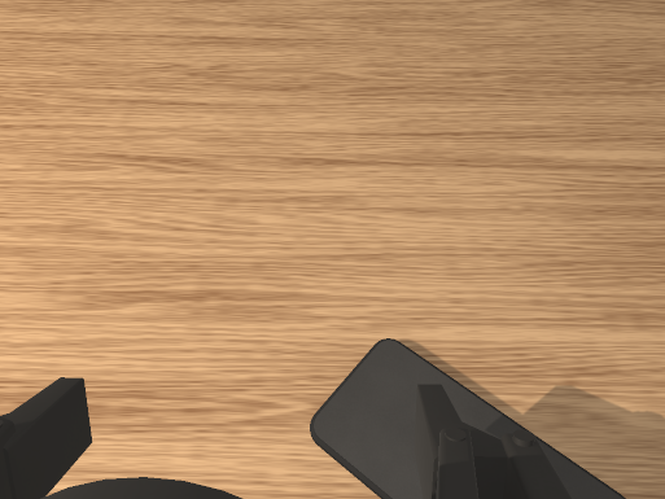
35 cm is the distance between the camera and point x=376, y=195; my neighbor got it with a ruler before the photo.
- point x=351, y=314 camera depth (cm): 29.3
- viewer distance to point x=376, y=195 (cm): 35
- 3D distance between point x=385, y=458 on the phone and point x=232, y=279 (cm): 13.8
